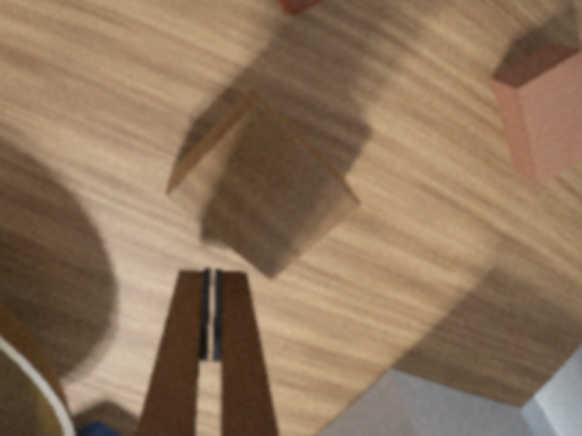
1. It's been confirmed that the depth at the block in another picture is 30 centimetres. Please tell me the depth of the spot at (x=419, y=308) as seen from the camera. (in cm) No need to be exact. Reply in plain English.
The camera sees the spot at (x=419, y=308) at a depth of 14 centimetres.
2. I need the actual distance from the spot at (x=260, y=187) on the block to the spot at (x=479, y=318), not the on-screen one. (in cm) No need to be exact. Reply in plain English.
Taking depth into account, the spot at (x=260, y=187) on the block and the spot at (x=479, y=318) are 10 centimetres apart.
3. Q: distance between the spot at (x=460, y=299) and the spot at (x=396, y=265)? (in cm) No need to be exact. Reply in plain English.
Between the spot at (x=460, y=299) and the spot at (x=396, y=265), the distance is 3 centimetres.
